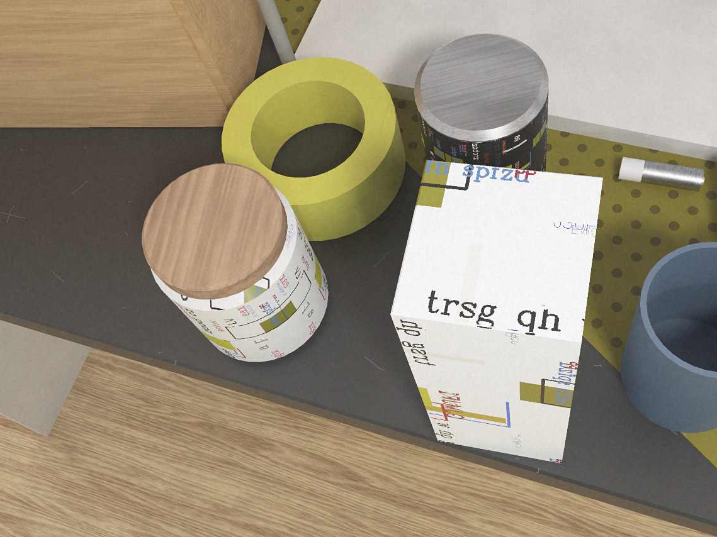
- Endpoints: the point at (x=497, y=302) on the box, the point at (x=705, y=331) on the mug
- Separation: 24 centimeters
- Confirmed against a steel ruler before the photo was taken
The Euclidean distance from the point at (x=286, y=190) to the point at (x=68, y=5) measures 18.3 centimeters.
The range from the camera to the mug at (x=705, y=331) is 50.4 centimeters.
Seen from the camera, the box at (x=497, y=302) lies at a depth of 32.5 centimeters.
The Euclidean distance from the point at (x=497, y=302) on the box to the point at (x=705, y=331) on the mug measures 24 centimeters.
